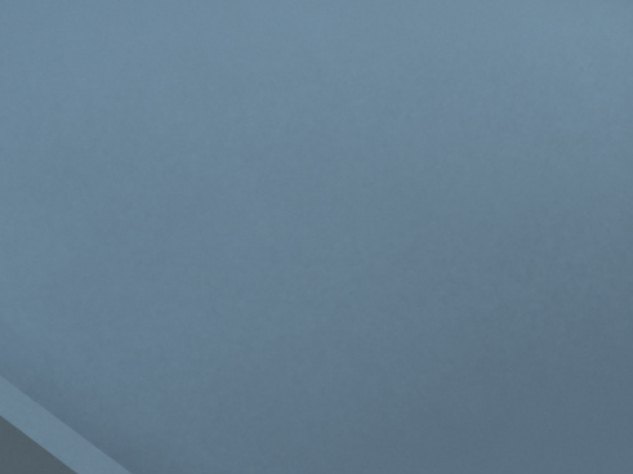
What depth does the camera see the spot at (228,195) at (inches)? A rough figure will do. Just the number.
24
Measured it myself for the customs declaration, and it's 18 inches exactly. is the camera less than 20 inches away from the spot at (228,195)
yes
